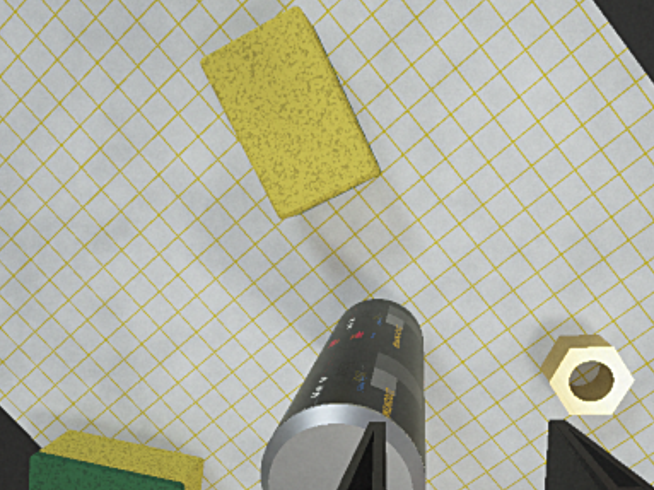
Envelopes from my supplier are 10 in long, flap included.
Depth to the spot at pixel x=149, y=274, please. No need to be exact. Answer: approx. 11 in
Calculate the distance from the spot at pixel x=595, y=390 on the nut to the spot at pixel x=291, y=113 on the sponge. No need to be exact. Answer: approx. 9 in
